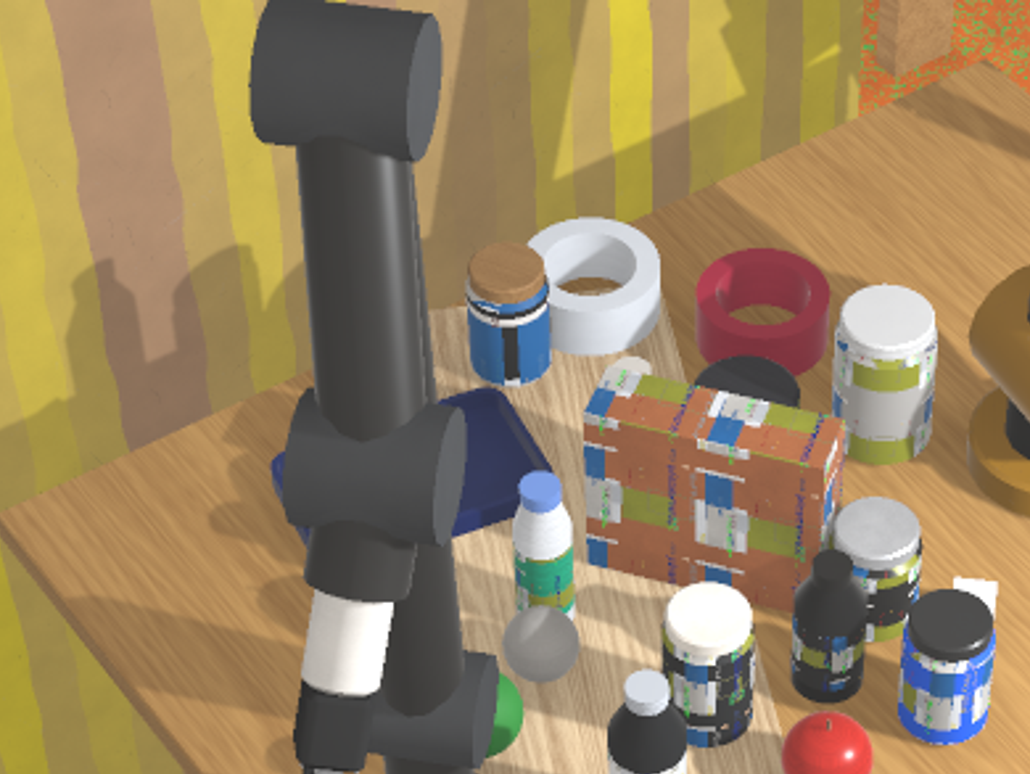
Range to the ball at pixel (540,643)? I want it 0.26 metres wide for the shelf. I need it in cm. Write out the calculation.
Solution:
Physical size ≈ 5.4 cm
Edge pixels: (515, 618), (567, 670)
Apparent size = √((567 - 515)² + (670 - 618)²) = 74 px
Focal length ≈ 3270 px
Depth = focal length · physical size / apparent size = 3270 · 5.4 / 74 = 238.6 cm
